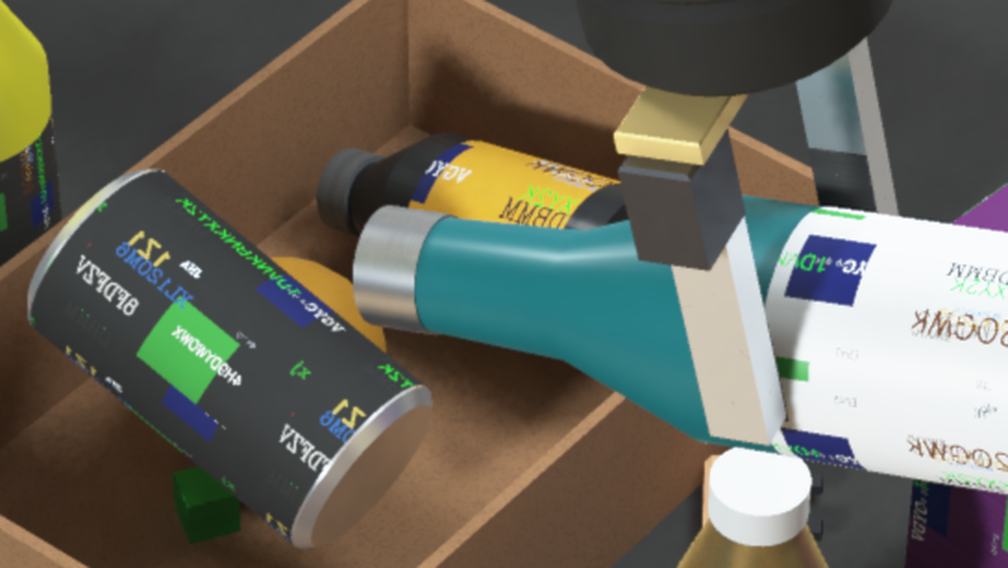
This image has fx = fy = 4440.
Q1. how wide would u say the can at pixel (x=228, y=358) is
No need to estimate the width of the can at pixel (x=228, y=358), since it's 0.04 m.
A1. 0.04 m.

